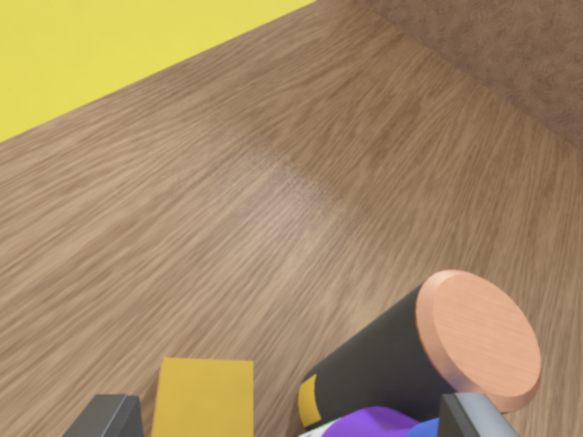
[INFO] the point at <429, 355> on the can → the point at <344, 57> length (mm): 438
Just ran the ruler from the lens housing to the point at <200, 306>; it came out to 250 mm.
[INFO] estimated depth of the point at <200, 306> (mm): 250
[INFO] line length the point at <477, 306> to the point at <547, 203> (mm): 379
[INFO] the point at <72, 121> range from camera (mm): 299
